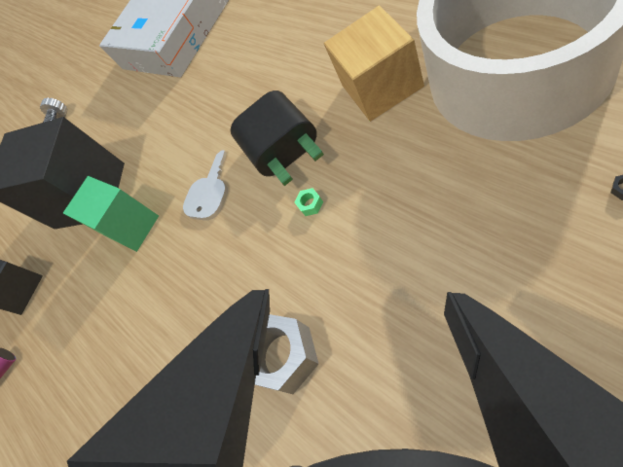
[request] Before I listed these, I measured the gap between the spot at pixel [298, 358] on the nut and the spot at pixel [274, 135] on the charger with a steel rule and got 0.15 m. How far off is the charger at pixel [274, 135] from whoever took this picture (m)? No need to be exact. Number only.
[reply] 0.31
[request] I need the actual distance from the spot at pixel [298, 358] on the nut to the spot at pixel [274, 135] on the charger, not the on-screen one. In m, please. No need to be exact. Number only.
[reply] 0.15
